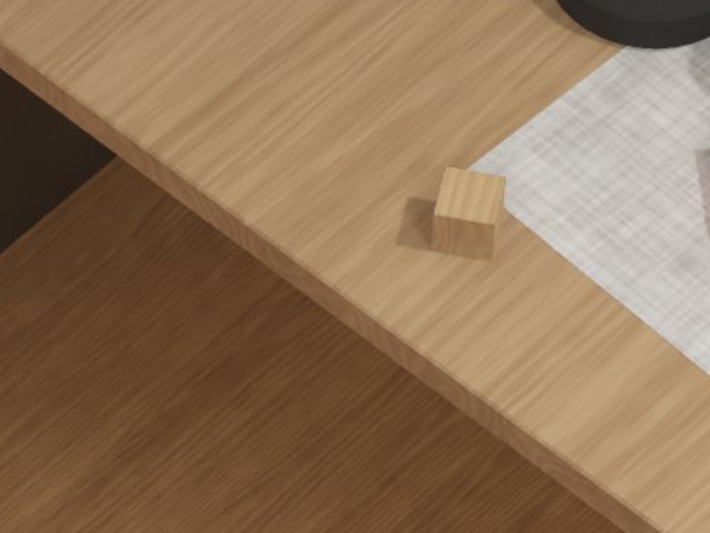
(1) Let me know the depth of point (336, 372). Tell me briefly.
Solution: 4.4 m, roughly.
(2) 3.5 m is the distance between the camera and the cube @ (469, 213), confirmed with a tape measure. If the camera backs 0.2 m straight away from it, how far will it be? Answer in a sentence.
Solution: That would be 3.7 m.
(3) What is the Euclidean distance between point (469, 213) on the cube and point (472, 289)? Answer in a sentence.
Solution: It comes to 0.05 m.
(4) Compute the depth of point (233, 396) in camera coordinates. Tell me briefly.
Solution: 4.38 m from the camera.
